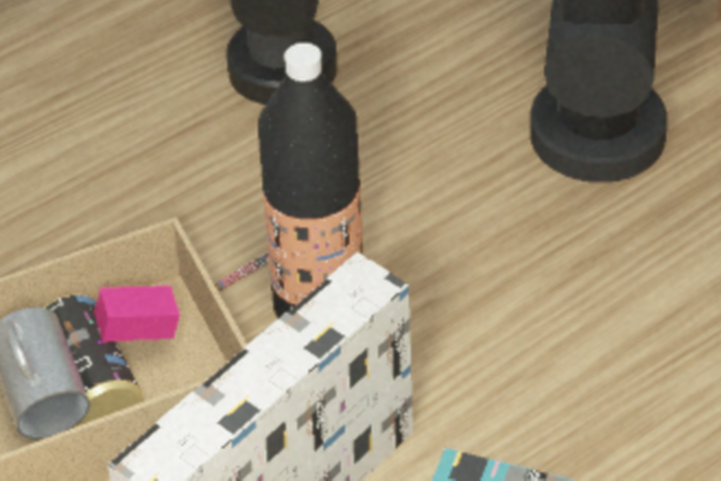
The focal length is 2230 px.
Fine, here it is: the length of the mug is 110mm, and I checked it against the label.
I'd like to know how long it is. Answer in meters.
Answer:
0.11
